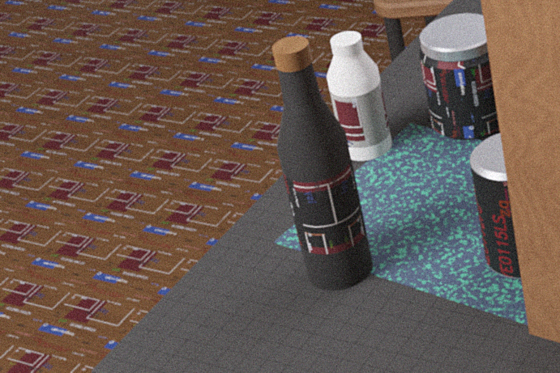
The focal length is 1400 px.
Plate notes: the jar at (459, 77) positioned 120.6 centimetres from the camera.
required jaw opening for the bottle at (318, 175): 5.2 centimetres
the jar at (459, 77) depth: 120.6 centimetres
